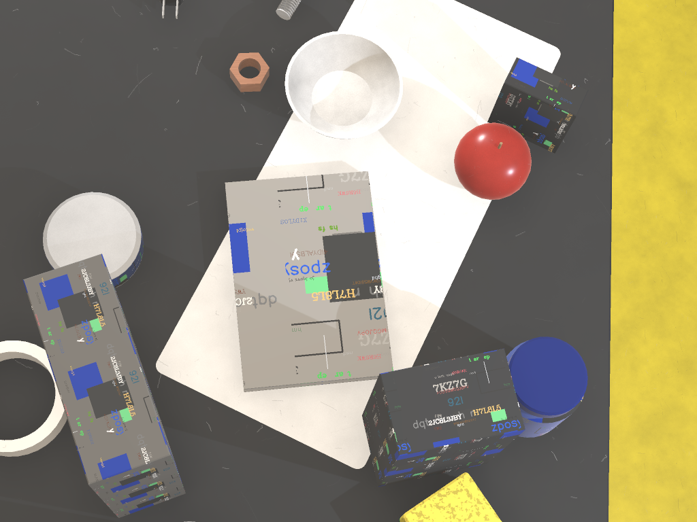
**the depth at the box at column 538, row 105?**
Approx. 1.135 m.

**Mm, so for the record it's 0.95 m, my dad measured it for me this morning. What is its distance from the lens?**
0.95 m.

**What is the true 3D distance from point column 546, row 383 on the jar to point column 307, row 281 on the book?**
Approx. 0.196 m.

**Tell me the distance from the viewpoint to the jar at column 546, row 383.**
Approx. 0.868 m.

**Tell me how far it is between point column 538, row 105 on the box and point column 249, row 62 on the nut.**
Approx. 0.23 m.

